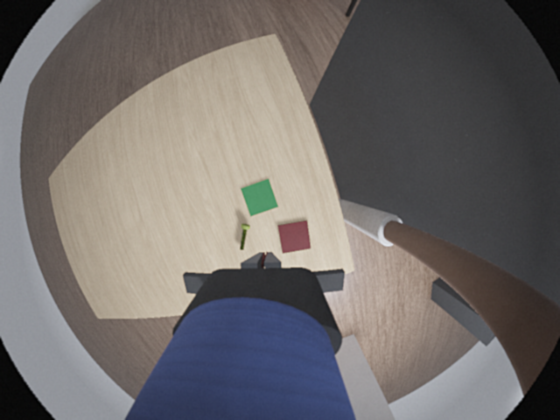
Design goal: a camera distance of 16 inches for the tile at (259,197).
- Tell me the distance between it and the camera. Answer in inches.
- The camera is separated from the tile at (259,197) by 18.3 inches.
